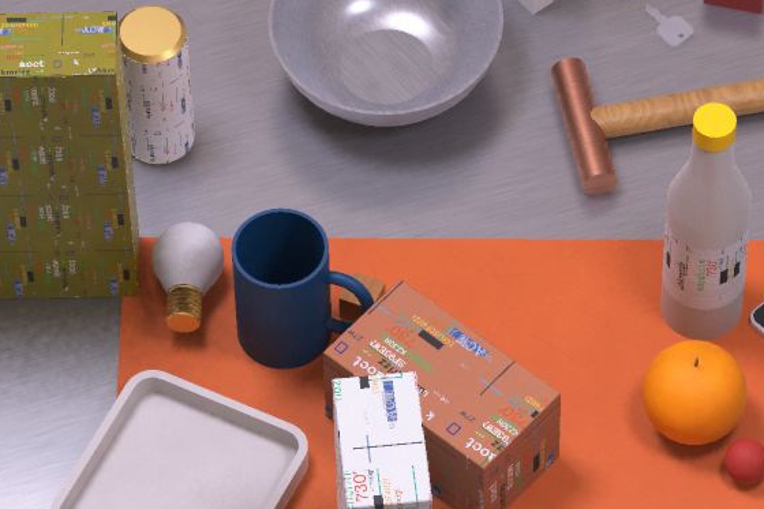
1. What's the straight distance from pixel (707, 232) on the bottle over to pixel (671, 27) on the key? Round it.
It's about 0.3 meters.
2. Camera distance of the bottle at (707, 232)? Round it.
It's 3.4 meters away.
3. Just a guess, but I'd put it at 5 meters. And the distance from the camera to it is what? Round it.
Depth: 3.4 meters.
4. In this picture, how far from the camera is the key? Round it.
Estimated at 3.7 meters.
